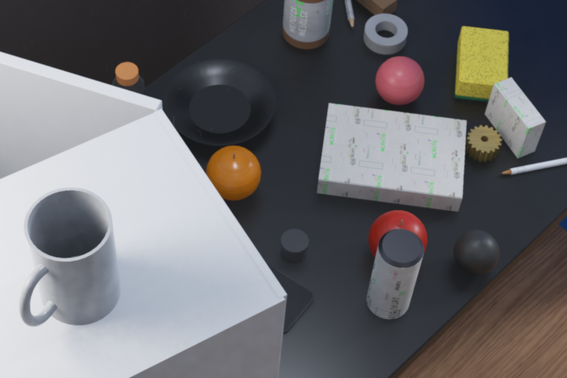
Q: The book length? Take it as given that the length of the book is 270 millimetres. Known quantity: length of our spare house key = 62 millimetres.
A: 270 millimetres.
